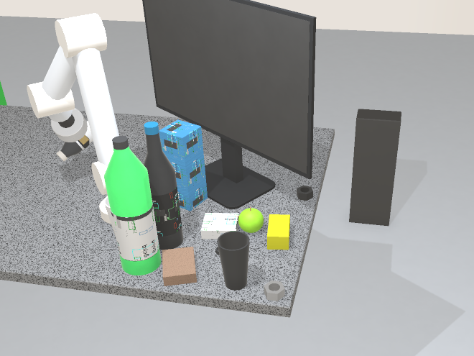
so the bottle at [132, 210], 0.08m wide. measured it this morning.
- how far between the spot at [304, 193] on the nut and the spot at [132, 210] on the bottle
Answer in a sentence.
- It comes to 0.47m.
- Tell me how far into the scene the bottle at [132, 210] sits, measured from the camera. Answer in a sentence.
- The camera is 1.16m from the bottle at [132, 210].
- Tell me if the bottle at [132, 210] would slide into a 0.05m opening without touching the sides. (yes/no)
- no
